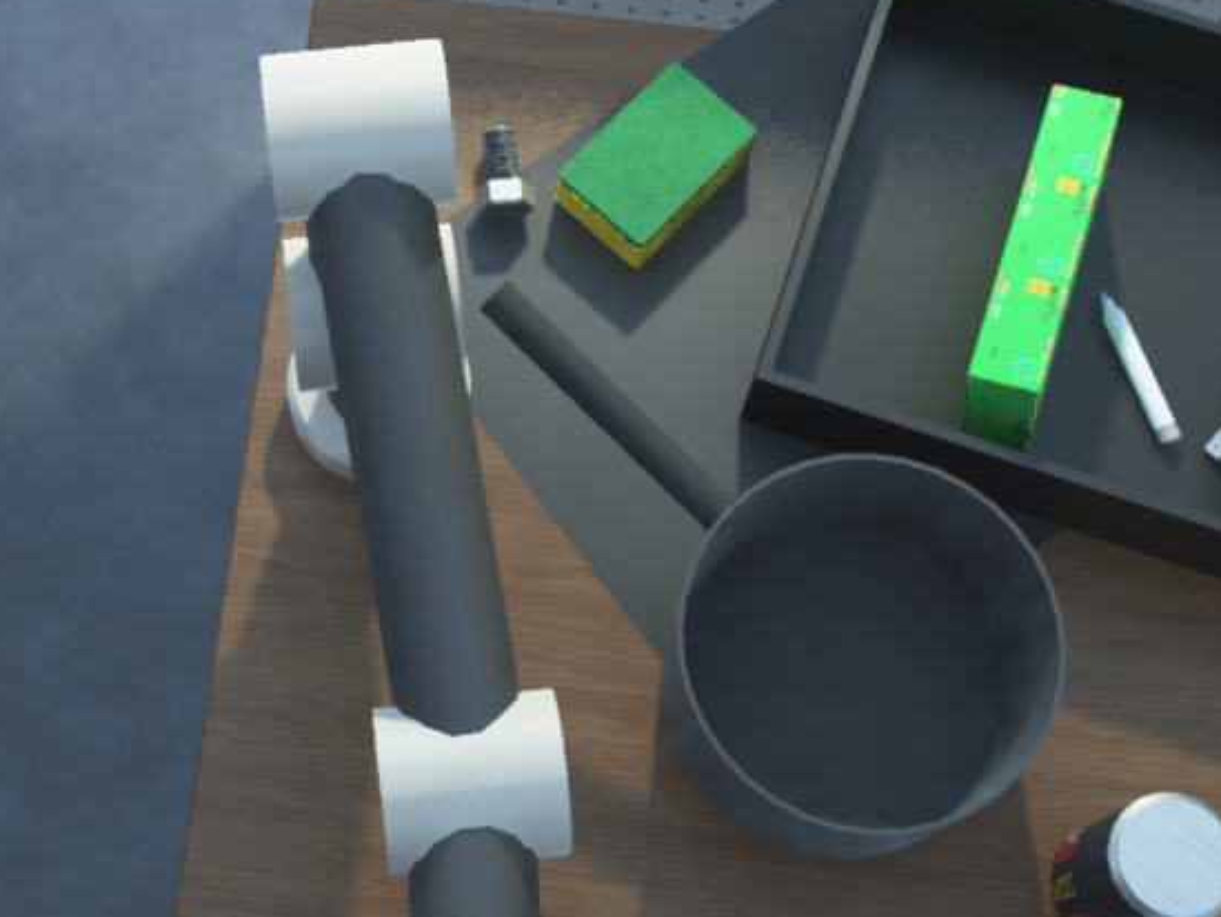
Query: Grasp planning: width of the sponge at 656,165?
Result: About 7cm.
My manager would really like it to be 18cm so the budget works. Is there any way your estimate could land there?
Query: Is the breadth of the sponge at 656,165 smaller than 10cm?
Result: Yes.
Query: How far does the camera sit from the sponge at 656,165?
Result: About 135cm.
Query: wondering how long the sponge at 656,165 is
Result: About 11cm.
